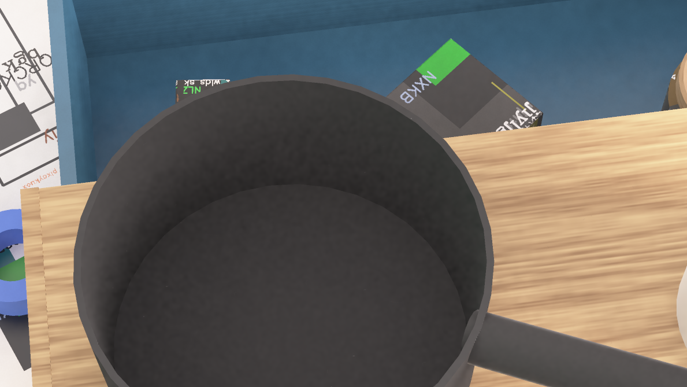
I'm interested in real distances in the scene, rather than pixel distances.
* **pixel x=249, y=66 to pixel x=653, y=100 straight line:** 9.3 inches
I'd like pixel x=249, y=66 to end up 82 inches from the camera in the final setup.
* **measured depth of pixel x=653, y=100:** 41.4 inches
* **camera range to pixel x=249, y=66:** 41.8 inches
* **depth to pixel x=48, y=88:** 42.1 inches
